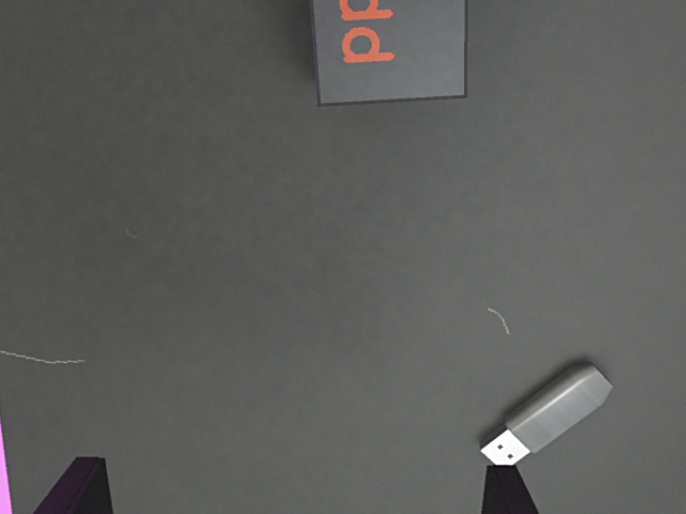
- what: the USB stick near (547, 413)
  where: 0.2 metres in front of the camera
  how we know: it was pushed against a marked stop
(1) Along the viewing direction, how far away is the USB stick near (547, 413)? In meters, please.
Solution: 0.2 metres
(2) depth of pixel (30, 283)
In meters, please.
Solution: around 0.19 metres
